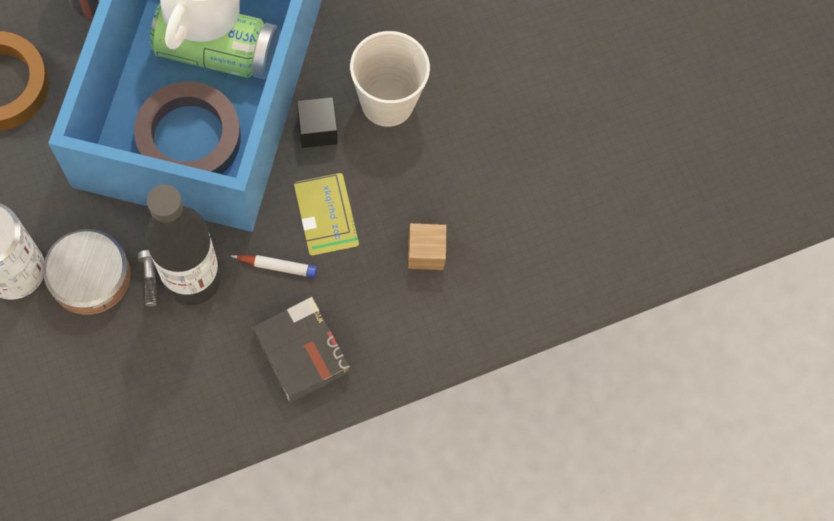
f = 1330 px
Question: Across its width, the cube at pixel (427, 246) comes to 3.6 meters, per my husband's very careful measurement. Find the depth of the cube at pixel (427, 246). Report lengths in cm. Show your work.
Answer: 3.6 meters can't be right, so I'll go by the picture.
Real span ≈ 3.8 cm
Endpoints: (409, 246), (445, 247)
Span in pixels = √((445 - 409)² + (247 - 246)²) = 36 px
Depth = focal length · real span / span in pixels = 1330 · 3.8 / 36 = 140.4 cm
